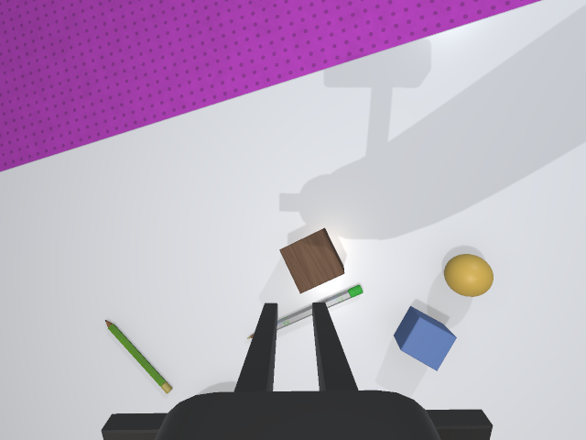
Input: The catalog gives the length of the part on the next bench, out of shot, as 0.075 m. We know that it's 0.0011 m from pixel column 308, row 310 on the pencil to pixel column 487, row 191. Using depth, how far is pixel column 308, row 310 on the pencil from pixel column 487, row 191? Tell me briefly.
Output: It looks closer to 0.235 m, so I'd double-check that 0.0011 m.
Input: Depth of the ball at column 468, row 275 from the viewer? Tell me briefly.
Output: 0.271 m from the camera.
